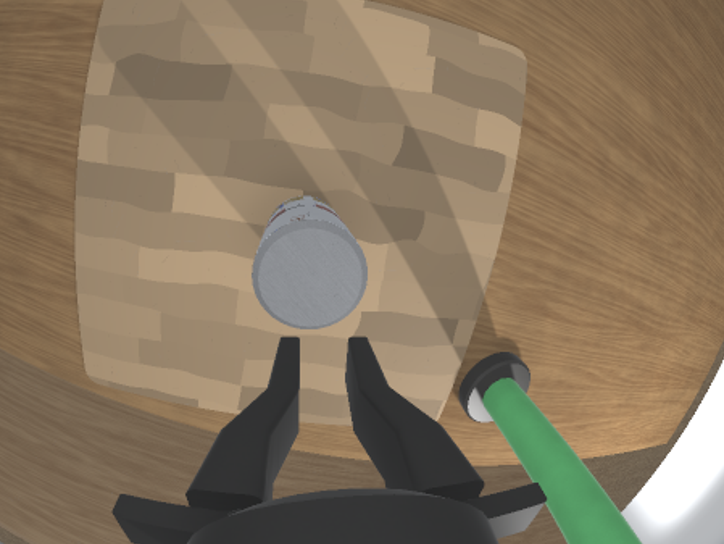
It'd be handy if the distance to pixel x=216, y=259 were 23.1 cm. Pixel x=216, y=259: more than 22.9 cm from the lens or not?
Yes
